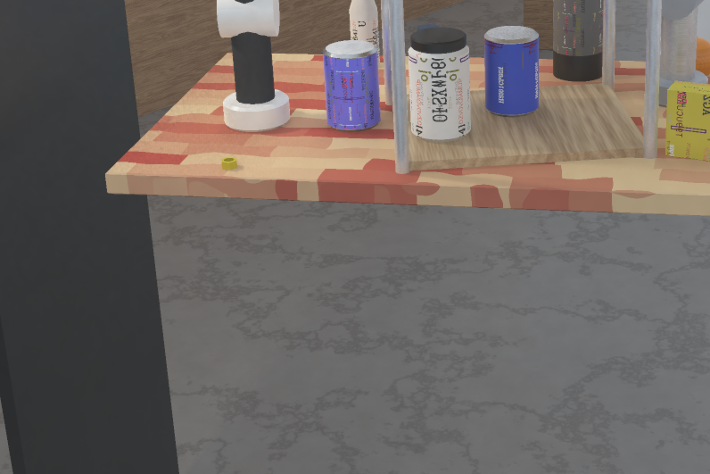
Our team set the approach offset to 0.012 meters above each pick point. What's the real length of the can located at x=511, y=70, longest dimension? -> 0.12 meters
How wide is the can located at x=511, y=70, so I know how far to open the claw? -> 0.07 meters
